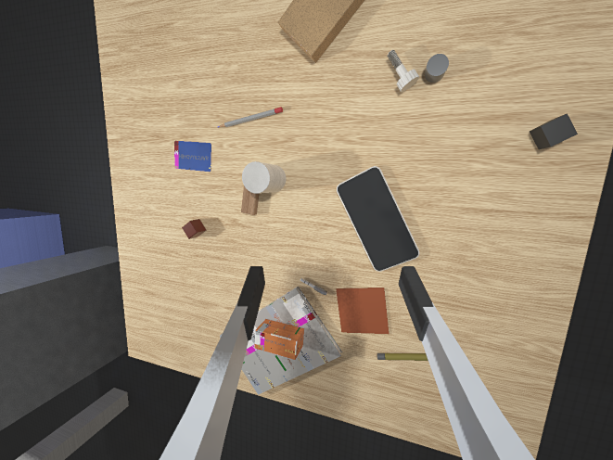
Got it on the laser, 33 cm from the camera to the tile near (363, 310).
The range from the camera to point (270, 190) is 31 cm.
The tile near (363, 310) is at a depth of 33 cm.
